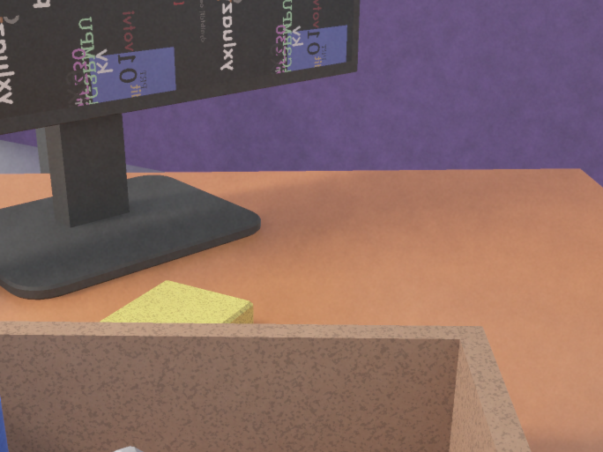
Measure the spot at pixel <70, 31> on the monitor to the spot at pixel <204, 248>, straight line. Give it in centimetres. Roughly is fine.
They're about 19 centimetres apart.
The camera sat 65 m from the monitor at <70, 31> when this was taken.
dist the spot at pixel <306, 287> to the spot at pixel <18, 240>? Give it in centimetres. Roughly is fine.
Somewhere around 23 centimetres.
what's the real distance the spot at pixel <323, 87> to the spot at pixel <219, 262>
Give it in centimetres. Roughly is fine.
Estimated: 238 centimetres.
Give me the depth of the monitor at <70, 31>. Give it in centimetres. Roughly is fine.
I think there's been a mix-up: it looks like 65 centimetres, not 65 m.
